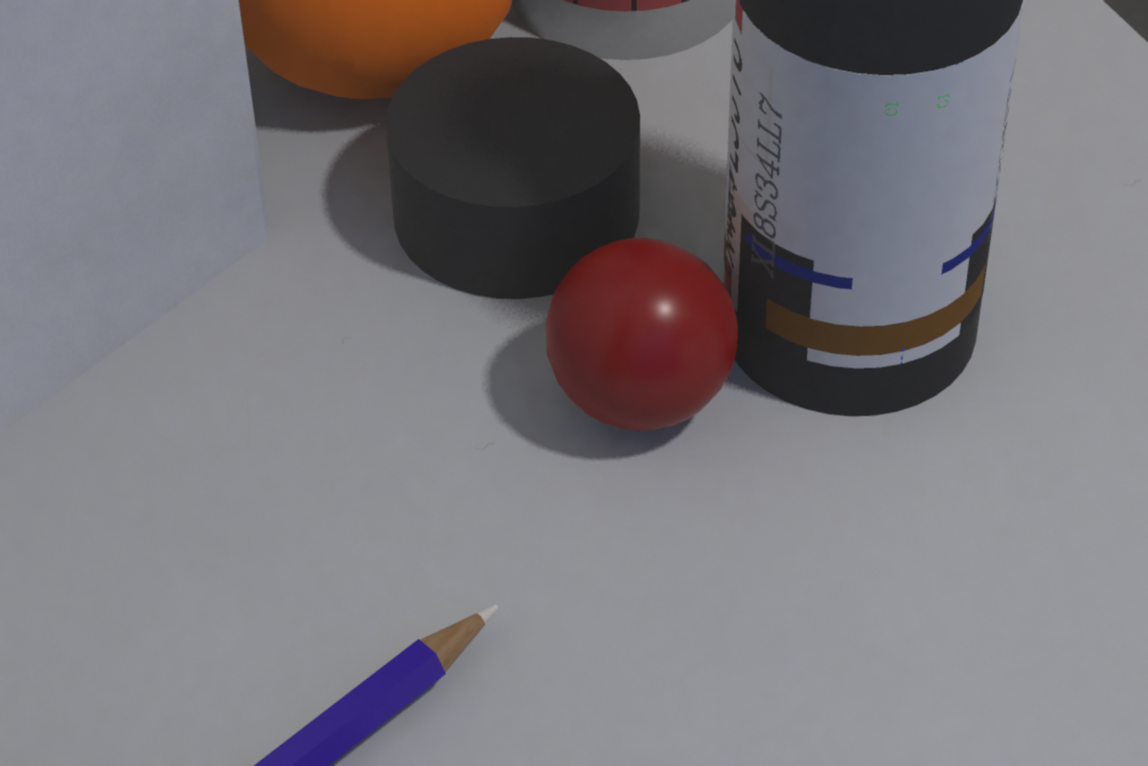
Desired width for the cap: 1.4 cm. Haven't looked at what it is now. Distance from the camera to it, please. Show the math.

True span: about 5.5 cm
Edges: (389, 167), (639, 167)
Apparent span = 639 - 389 = 250 px
Focal length: about 2670 px
Distance = focal length * true span / apparent span = 2670 * 5.5 / 250 = 58.7 cm
